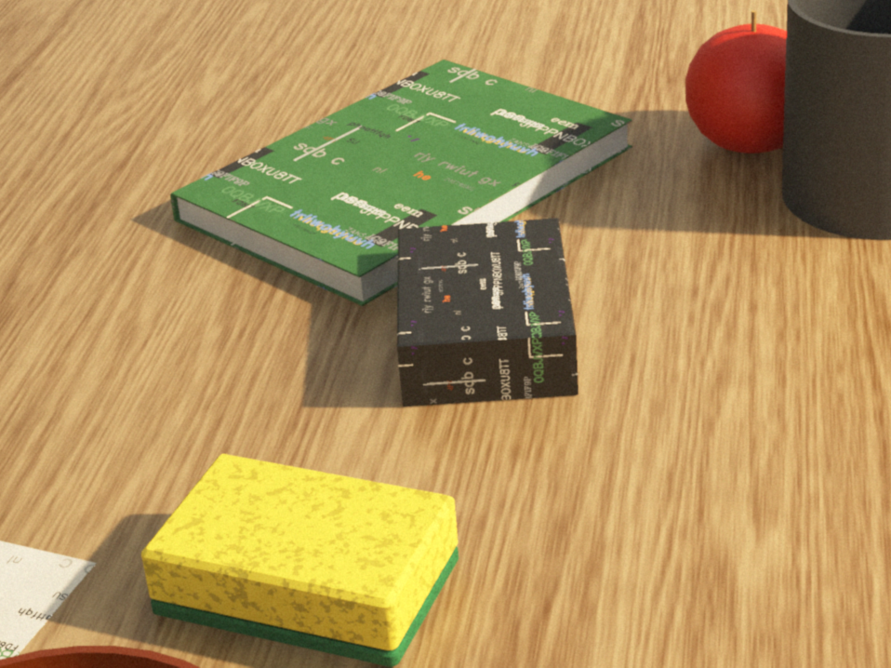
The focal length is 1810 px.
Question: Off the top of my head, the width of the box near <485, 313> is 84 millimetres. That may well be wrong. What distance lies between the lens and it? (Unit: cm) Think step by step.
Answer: True size ≈ 6.8 cm
Edges: (397, 317), (571, 306)
Size in the image = √((571 - 397)² + (317 - 306)²) = 174 px
Depth = focal length × true size / size in the image = 1810 × 6.8 / 174 = 70.7 cm
